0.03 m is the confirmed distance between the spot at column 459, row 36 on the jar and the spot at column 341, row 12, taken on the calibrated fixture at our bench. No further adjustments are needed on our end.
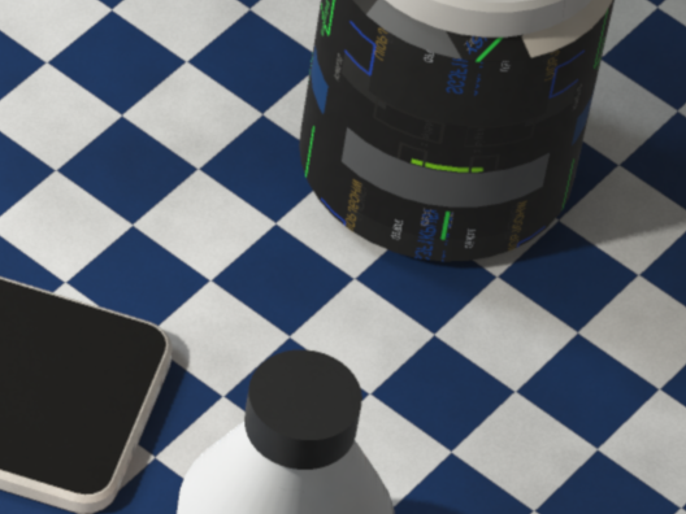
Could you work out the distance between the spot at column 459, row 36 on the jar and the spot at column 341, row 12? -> 0.03 m
